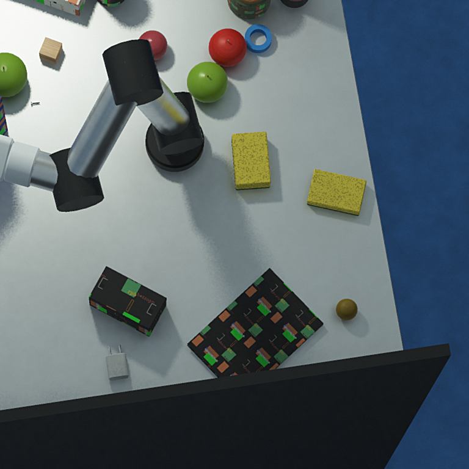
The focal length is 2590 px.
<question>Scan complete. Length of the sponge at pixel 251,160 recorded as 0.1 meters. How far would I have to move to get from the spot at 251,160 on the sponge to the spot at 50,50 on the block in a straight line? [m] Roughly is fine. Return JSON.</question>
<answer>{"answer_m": 0.4}</answer>
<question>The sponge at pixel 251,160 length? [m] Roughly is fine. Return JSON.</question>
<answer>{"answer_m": 0.1}</answer>
